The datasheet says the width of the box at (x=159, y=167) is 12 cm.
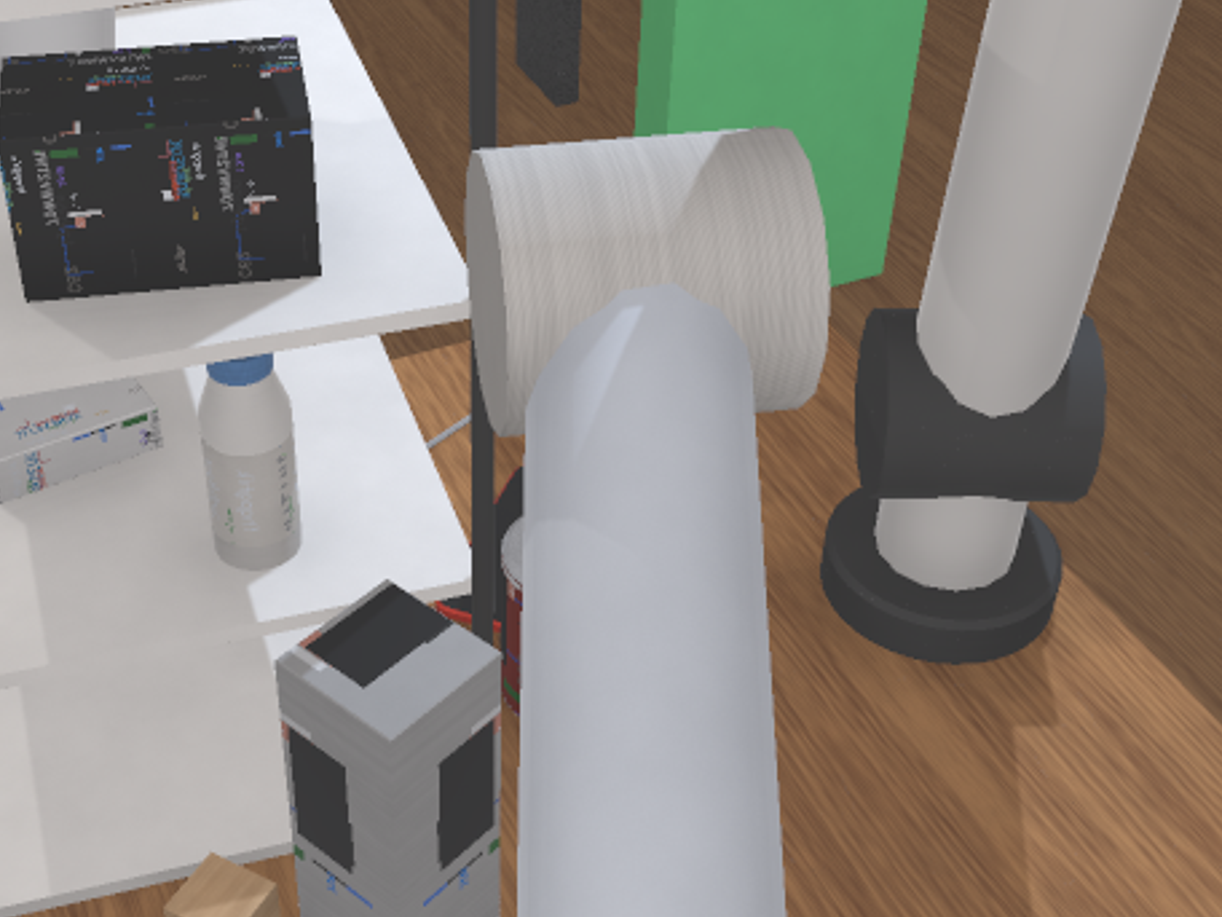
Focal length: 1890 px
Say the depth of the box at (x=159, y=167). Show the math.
Physical span = 12.0 cm (as stated)
Endpoints: (4, 180), (311, 157)
Span in pixels = √((311 - 4)² + (180 - 157)²) = 308 px
Distance = focal length · physical span / span in pixels = 1890 · 12.0 / 308 = 73.6 cm
